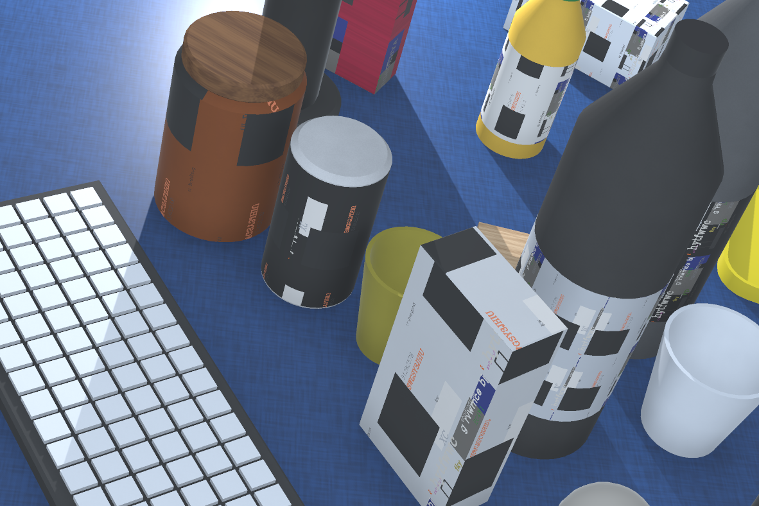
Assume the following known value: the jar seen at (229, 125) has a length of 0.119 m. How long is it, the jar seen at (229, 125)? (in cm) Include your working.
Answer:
Physical size ~ 11.9 cm, as given
No estimate is needed, so the answer is 11.9 cm.
